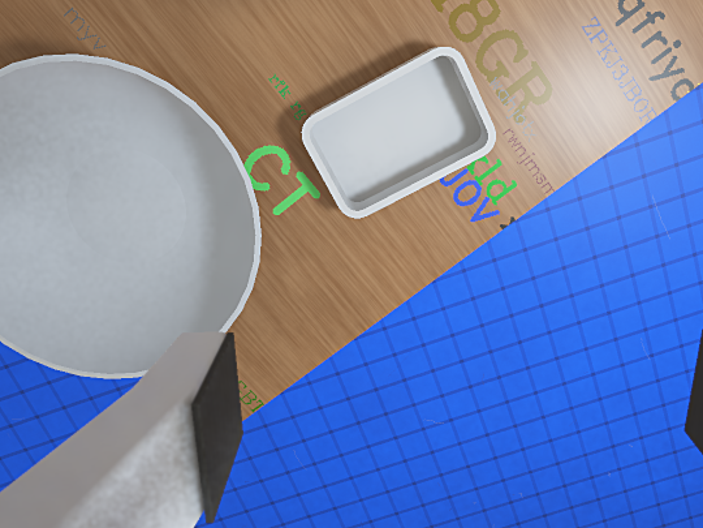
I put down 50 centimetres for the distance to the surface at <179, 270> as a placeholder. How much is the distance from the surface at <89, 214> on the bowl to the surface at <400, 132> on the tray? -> The distance from the surface at <89, 214> on the bowl to the surface at <400, 132> on the tray is 18.4 centimetres.
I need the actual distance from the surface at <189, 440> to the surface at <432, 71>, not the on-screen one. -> As the crow flies, the surface at <189, 440> to the surface at <432, 71> is 29.7 centimetres.
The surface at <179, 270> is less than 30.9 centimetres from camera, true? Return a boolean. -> false
